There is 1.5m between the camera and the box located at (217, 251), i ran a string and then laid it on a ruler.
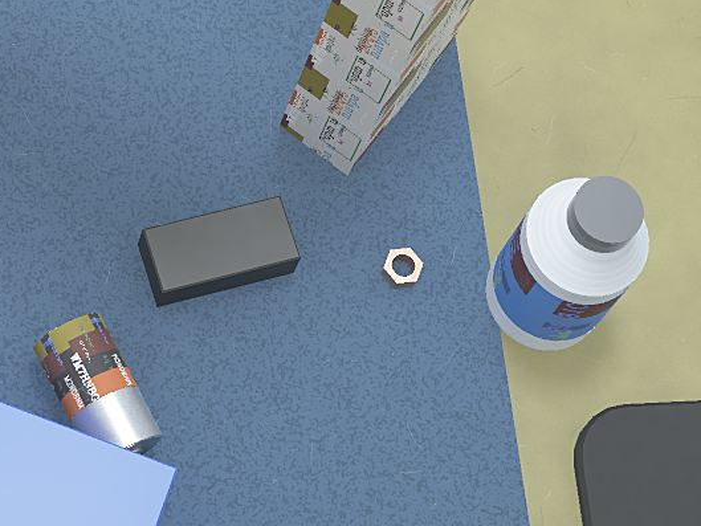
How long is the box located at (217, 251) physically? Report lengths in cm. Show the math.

Depth = 150.0 cm (from the question)
Edges: (146, 269), (292, 232)
Apparent size = √((292 - 146)² + (269 - 232)²) = 151 px
Focal length ≈ 2750 px
Physical size = depth · apparent size / focal length = 150.0 · 151 / 2750 = 8.2 cm
